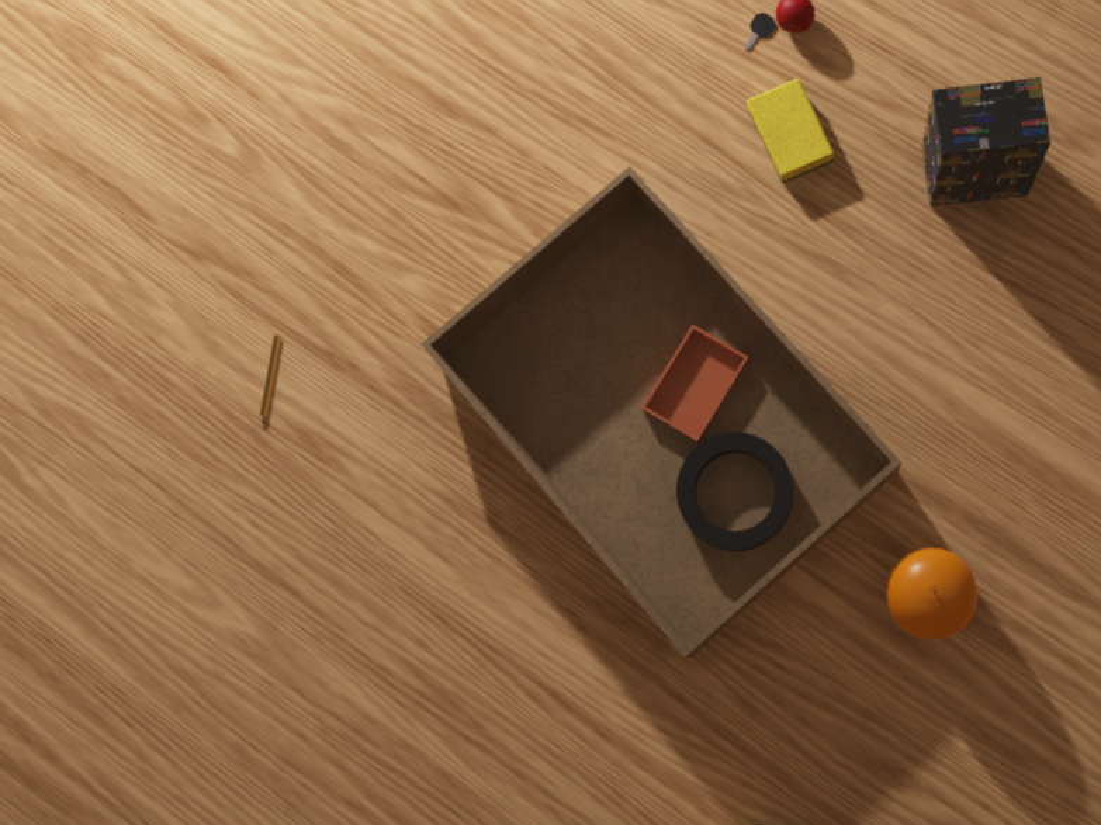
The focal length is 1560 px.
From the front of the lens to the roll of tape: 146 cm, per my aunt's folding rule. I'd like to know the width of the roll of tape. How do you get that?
Distance = 146.0 cm (from the question)
Endpoints: (684, 516), (786, 466)
Size in the image = √((786 − 684)² + (516 − 466)²) = 114 px
Physical size = distance × size in the image / focal length = 146.0 × 114 / 1560 = 10.7 cm
